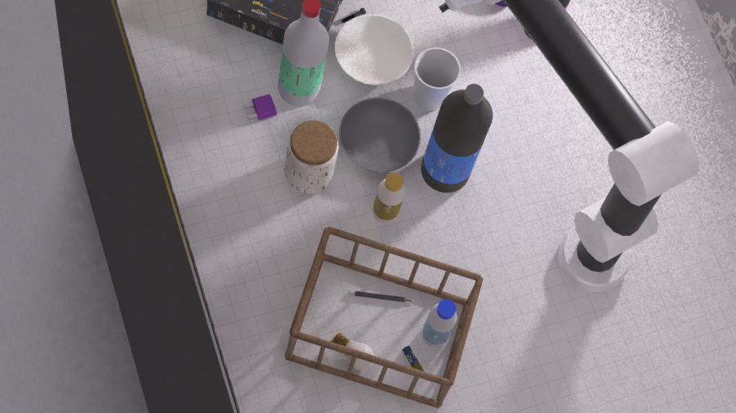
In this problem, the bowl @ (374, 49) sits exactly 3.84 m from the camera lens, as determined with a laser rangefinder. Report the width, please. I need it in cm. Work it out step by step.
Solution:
Distance from the camera ≈ 384.0 cm (from the question)
Edge pixels: (347, 22), (401, 76)
Apparent size = sqrt((401 - 347)^2 + (76 - 22)^2) = 76 px
Focal length ≈ 1640 px
Real size = distance from the camera * apparent size / focal length = 384.0 * 76 / 1640 = 17.8 cm
